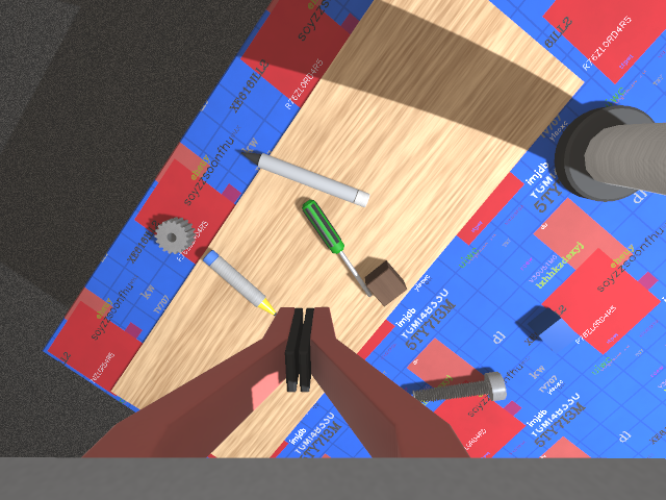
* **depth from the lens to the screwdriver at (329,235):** 42.8 cm
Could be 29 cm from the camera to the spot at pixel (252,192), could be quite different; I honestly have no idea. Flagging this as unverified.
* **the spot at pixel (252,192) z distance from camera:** 43.6 cm
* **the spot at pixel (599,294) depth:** 45.1 cm
